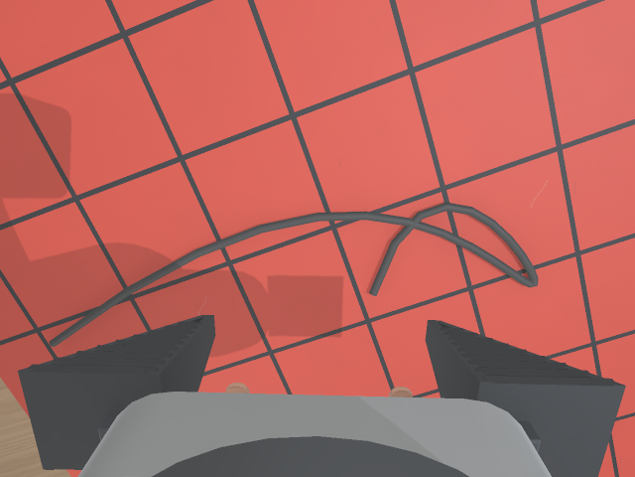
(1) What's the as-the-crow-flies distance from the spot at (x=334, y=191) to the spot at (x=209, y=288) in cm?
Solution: 7.2
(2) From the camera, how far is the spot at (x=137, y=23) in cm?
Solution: 15.5
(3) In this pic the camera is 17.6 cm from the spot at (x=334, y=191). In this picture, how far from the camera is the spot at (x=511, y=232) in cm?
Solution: 18.2
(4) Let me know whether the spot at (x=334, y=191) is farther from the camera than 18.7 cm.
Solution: no
